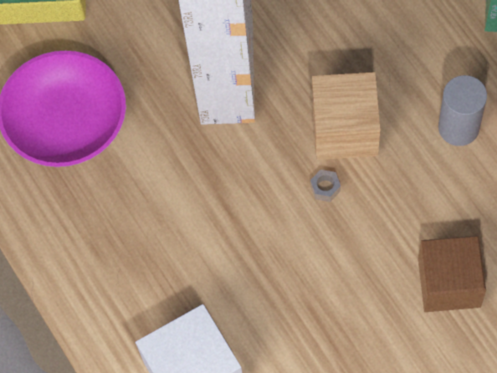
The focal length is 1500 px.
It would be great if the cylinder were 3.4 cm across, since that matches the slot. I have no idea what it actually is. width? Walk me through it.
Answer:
Depth ≈ 104.8 cm
Edge pixels: (441, 105), (482, 115)
Size in the image = √((482 - 441)² + (115 - 105)²) = 42 px
Actual size = depth · size in the image / focal length = 104.8 · 42 / 1500 = 2.9 cm
